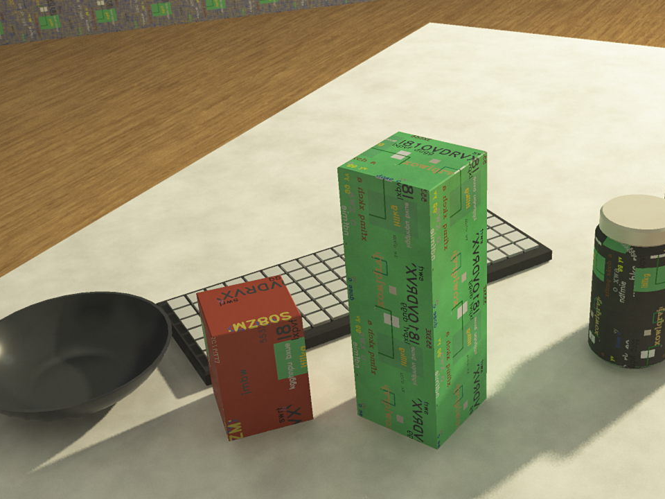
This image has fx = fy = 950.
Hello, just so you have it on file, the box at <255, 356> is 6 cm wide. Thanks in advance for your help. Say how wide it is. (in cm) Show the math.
Real size = 6.0 cm, as given
So the width is 6.0 cm.
